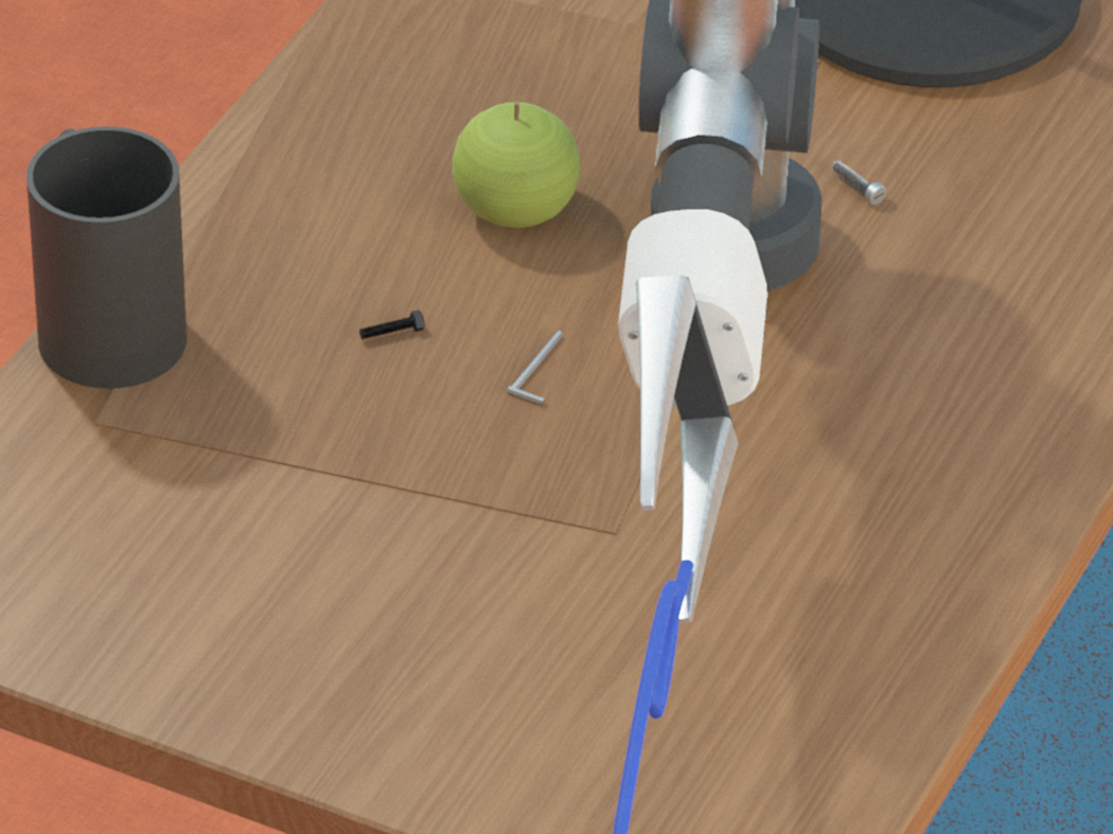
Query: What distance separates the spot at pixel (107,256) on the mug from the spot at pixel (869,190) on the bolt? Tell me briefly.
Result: The distance is about 0.41 meters.
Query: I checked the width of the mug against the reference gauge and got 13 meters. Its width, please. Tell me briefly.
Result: It looks closer to 0.07 meters, so I'd double-check that 13 meters.
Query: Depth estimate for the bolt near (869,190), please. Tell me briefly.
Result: Its depth is about 2.72 meters.
